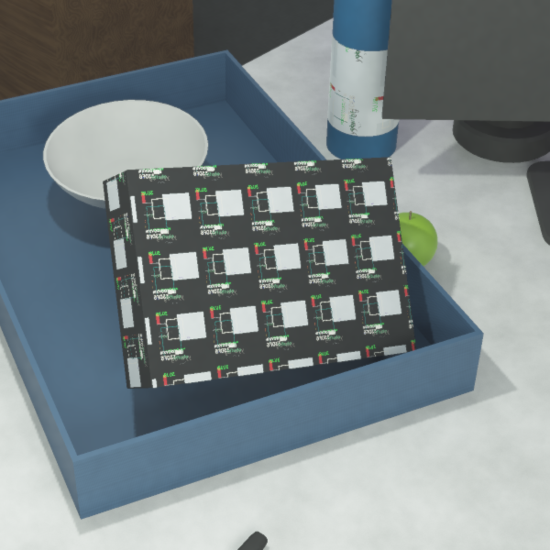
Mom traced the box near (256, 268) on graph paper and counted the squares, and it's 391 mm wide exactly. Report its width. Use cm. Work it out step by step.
Real size ≈ 39.1 cm (your figure)
So the width is 39.1 cm.
